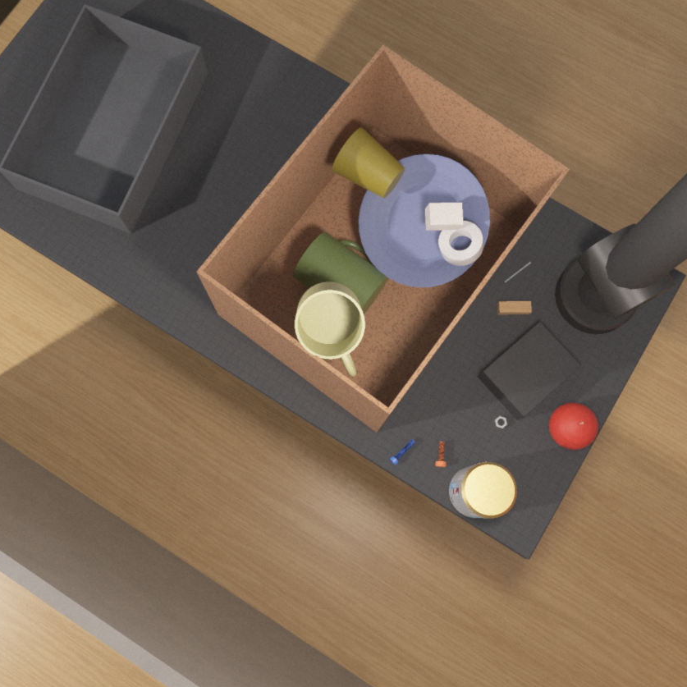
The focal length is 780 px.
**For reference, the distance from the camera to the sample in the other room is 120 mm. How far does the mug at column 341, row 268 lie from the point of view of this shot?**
Estimated at 1123 mm.

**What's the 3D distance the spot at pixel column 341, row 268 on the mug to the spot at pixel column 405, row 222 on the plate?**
Around 119 mm, point to point.

